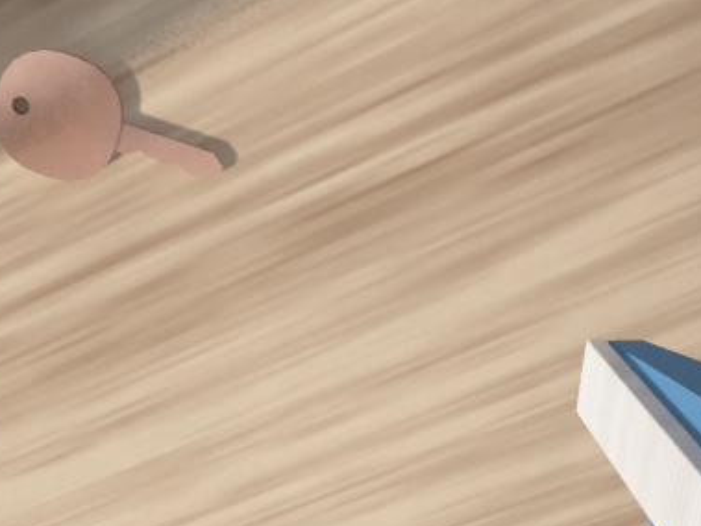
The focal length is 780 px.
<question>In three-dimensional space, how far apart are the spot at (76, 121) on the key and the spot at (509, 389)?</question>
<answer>Approximately 12.6 cm</answer>
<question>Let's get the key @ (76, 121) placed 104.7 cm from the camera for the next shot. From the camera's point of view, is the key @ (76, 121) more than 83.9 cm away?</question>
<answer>No</answer>
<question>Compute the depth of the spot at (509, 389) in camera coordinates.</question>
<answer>Approximately 20.8 cm</answer>
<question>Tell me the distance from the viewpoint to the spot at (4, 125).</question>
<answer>Approximately 17 cm</answer>
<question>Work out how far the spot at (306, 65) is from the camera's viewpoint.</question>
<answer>Approximately 17.5 cm</answer>
